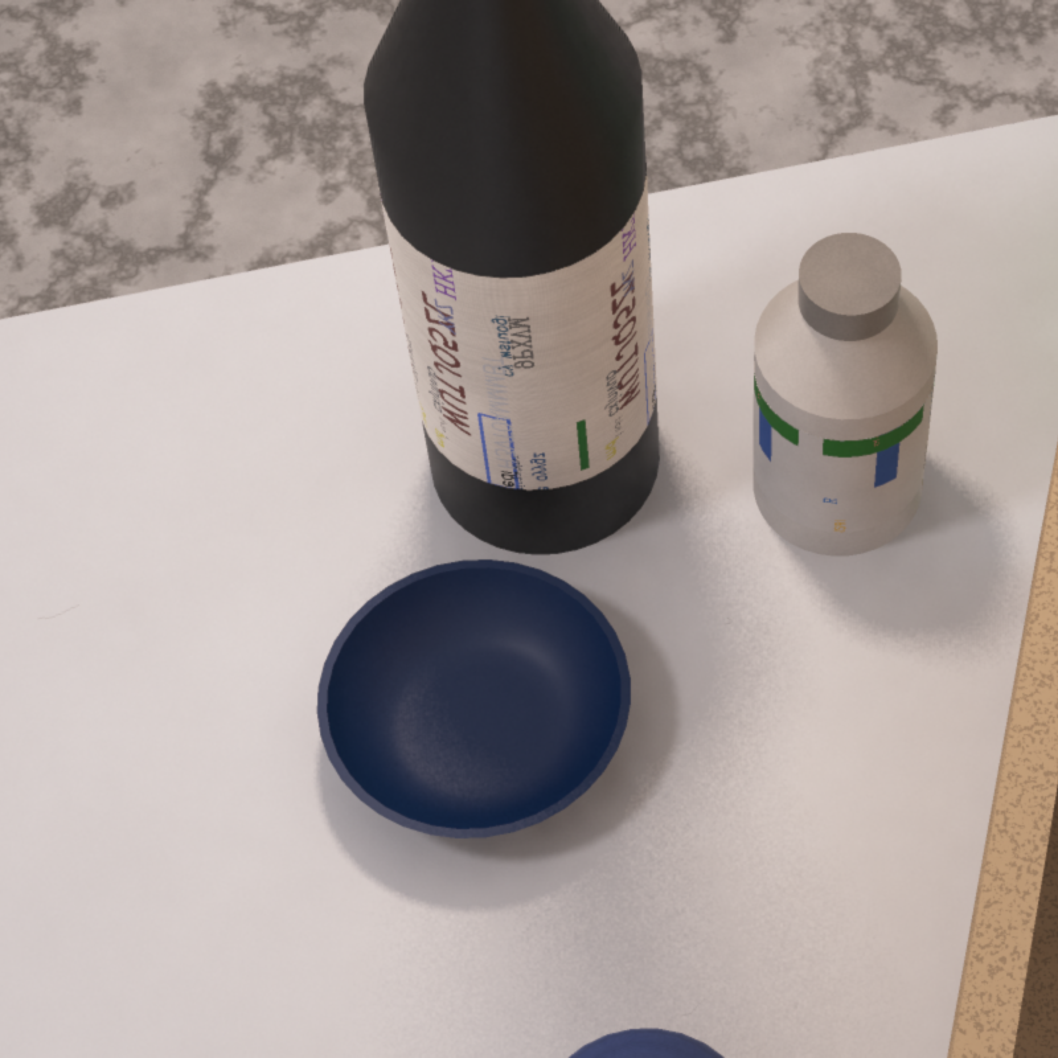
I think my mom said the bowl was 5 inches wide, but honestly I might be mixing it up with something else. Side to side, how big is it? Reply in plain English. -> The width across the bowl works out to 3.7 inches.
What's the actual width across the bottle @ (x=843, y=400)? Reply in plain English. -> Measured across, the bottle @ (x=843, y=400) comes to 2.1 inches.
